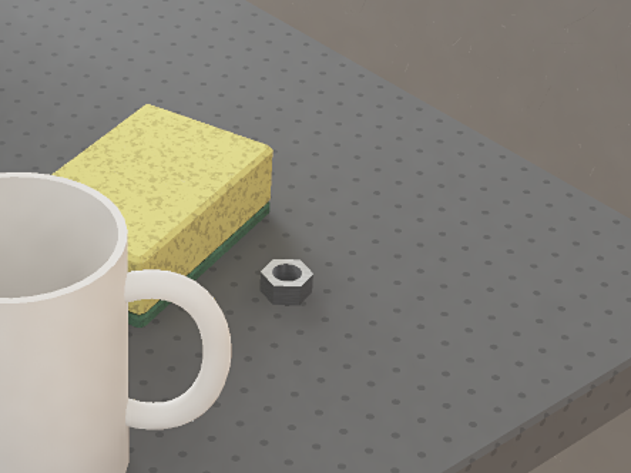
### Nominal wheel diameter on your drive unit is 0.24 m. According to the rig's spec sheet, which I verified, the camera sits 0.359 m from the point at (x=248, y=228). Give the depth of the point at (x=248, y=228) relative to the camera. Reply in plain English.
The point at (x=248, y=228) sits 0.359 m from the camera.

